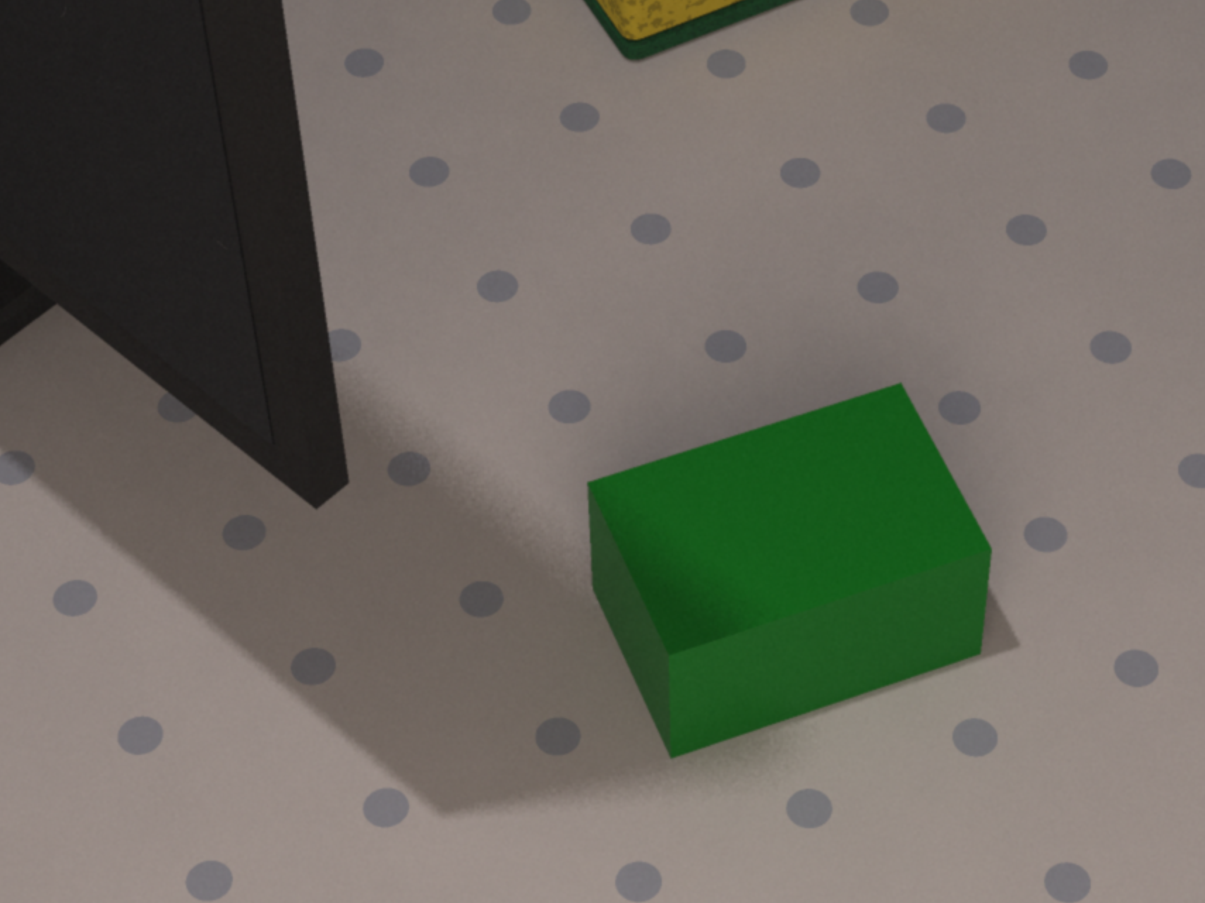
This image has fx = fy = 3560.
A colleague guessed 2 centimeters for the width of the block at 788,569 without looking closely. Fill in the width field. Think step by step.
Depth ≈ 72.0 cm
Edge pixels: (610, 627), (967, 506)
Size in pixels = √((967 − 610)² + (627 − 506)²) = 377 px
Actual size = depth × size in pixels ÷ focal length = 72.0 × 377 ÷ 3560 = 7.6 cm
